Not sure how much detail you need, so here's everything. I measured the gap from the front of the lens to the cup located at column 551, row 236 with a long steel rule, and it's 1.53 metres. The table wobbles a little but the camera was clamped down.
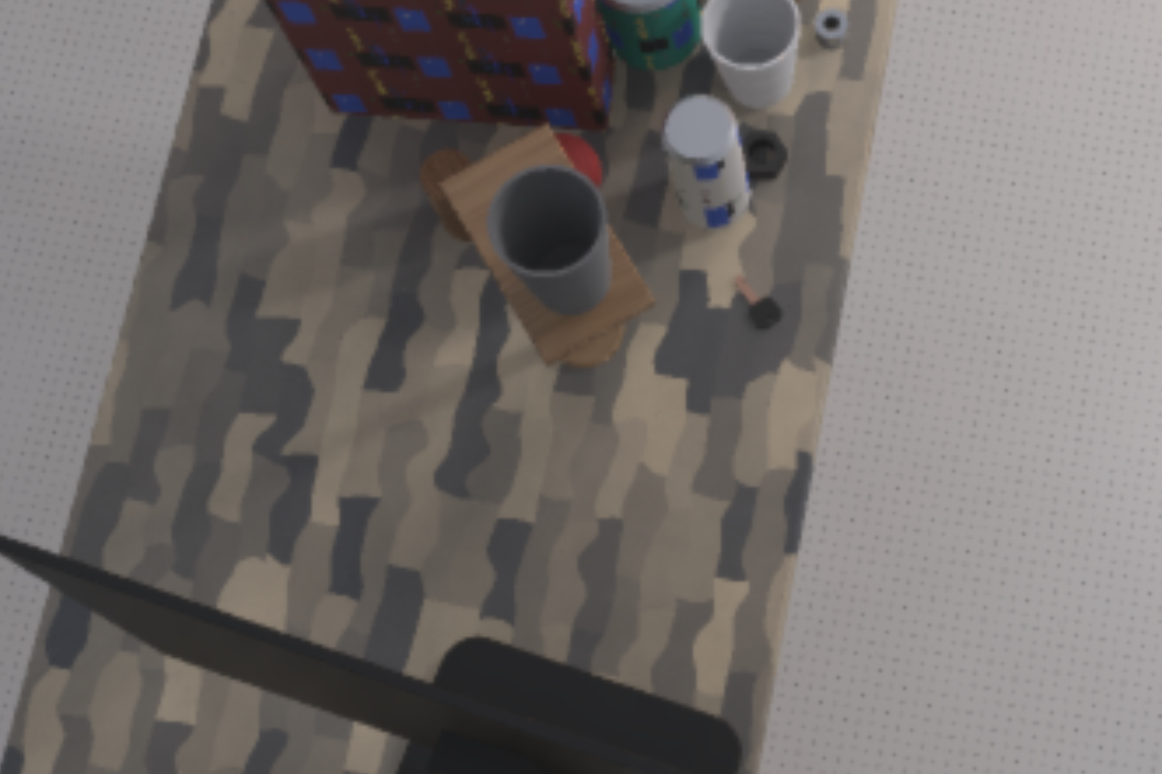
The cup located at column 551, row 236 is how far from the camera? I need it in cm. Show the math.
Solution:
Distance ≈ 153.0 cm (your figure)
Answer: 153.0 cm
